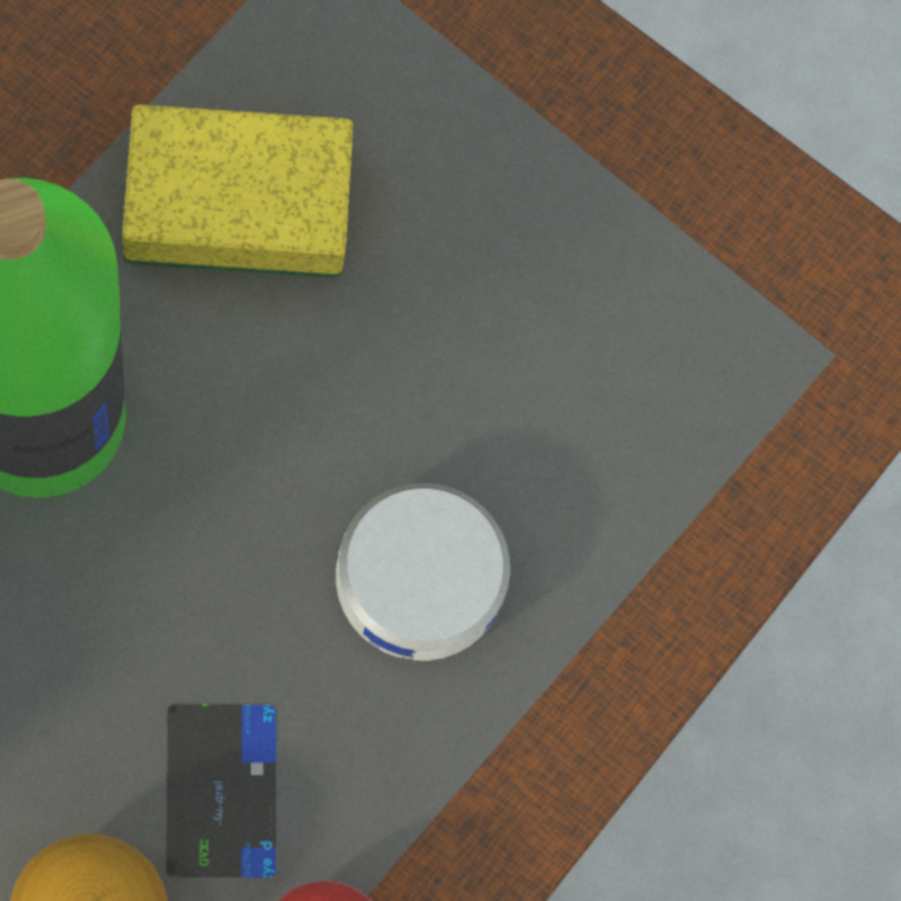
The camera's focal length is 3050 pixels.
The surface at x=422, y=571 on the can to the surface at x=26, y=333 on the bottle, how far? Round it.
0.3 m.
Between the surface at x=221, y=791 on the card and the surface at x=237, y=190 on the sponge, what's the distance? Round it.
0.3 m.
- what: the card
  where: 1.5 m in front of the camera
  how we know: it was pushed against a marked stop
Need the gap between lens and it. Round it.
1.5 m.
